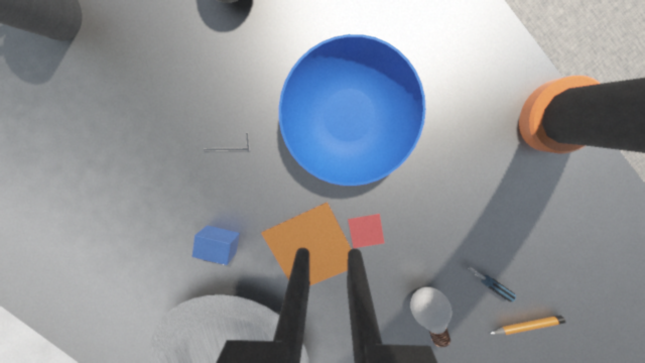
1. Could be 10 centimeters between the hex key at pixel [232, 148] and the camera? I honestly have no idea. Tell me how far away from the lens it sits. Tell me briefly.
Close to 33.7 centimeters.
